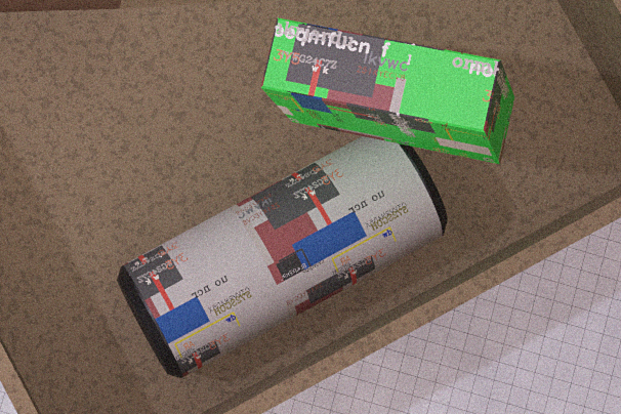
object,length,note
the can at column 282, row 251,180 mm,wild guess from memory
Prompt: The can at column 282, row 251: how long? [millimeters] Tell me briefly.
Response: The span of the can at column 282, row 251 along its longest direction is 135 mm.

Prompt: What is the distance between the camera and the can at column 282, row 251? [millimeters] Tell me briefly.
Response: The z-distance from the camera to the can at column 282, row 251 is 924 mm.

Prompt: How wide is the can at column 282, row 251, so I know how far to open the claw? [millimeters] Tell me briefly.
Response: For the can at column 282, row 251, the width is 52 mm.

